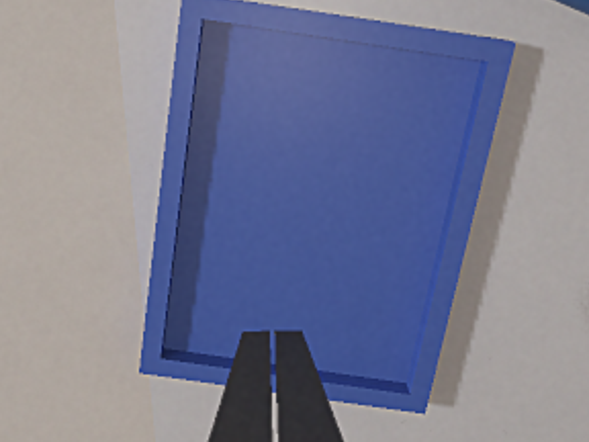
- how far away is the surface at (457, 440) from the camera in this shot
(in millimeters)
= 272
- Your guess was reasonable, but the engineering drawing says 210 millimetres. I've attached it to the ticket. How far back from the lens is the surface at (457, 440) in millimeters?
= 210
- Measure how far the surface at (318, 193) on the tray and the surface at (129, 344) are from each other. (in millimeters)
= 71
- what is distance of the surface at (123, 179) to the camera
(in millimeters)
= 179
